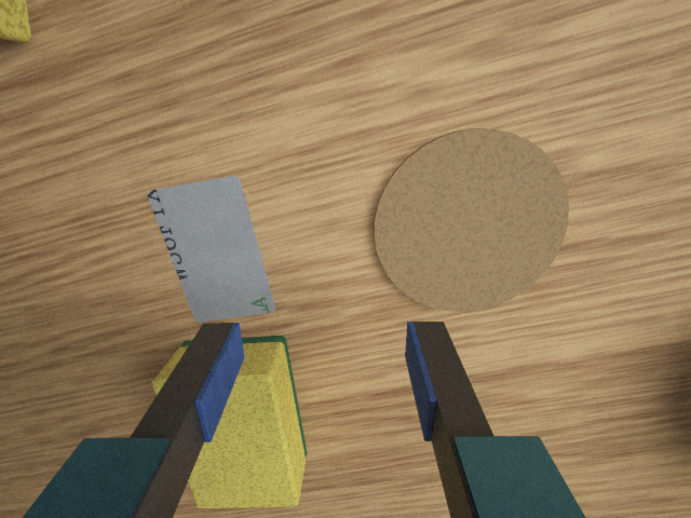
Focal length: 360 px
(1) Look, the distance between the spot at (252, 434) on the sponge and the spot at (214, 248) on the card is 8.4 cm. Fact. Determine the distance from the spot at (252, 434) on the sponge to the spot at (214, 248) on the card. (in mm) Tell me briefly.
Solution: Based on your figure, 84 millimeters.
